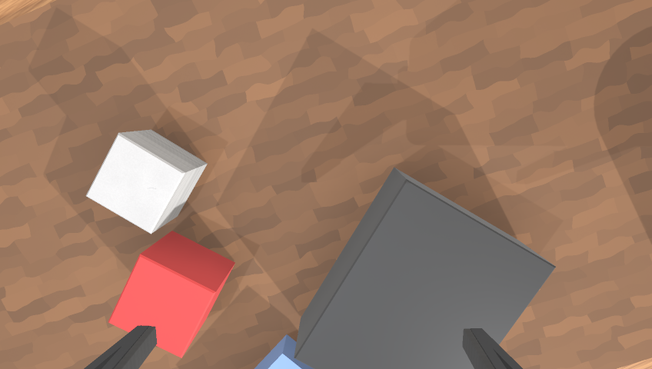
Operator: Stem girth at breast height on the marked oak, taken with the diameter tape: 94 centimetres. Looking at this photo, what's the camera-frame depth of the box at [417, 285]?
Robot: 21.7 centimetres.
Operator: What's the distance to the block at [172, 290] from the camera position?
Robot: 22.2 centimetres.
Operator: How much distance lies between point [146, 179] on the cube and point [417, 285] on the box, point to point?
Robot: 15.5 centimetres.
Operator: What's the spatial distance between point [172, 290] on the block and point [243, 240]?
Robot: 5.6 centimetres.
